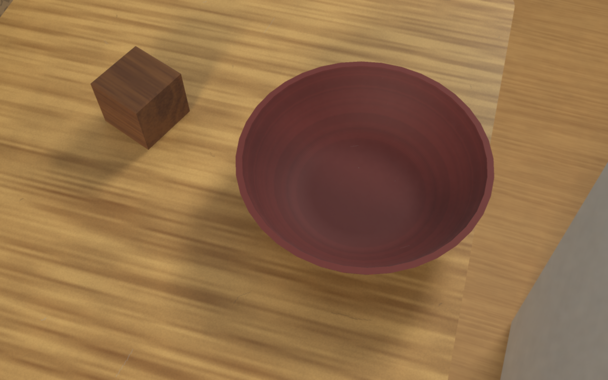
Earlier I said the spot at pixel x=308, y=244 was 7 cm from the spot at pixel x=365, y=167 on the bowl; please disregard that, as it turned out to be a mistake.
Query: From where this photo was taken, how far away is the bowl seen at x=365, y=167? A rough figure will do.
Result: 36 cm
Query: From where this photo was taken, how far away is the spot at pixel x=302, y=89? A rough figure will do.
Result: 35 cm
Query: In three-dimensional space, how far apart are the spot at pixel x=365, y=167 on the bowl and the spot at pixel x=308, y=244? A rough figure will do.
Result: 6 cm
